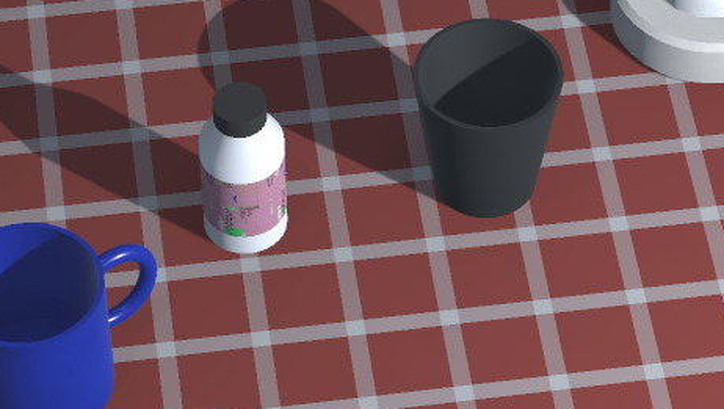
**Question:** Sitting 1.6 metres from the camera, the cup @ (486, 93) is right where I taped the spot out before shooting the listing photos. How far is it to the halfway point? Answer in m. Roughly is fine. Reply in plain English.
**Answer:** It works out to 0.8 metres.

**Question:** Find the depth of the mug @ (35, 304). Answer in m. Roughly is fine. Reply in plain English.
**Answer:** Depth: 1.5 metres.

